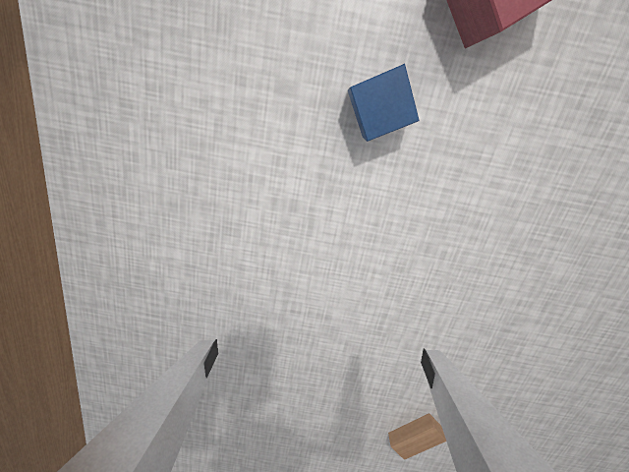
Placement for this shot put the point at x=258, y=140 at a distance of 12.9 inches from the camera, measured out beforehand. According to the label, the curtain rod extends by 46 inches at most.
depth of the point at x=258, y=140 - 12.9 inches
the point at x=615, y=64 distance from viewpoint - 11.2 inches
